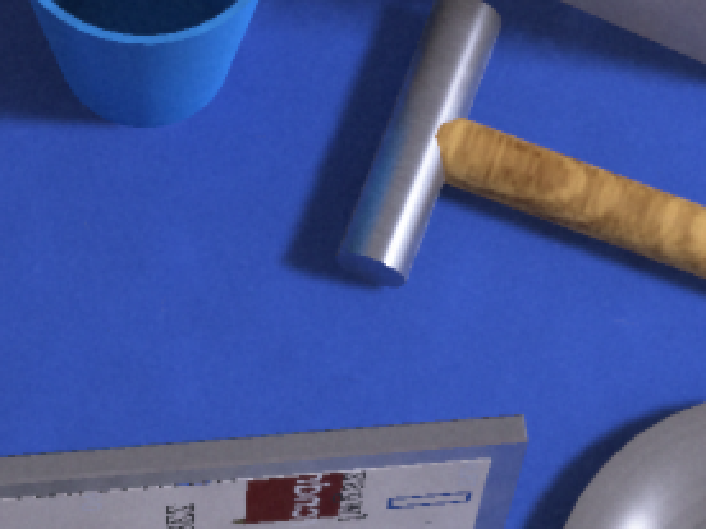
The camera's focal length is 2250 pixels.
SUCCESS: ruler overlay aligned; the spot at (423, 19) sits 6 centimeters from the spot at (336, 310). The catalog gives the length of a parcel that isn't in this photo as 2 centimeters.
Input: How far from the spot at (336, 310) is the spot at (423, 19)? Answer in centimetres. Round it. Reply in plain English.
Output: In the real scene, the spot at (423, 19) and the spot at (336, 310) are separated by 6 centimeters, point to point.
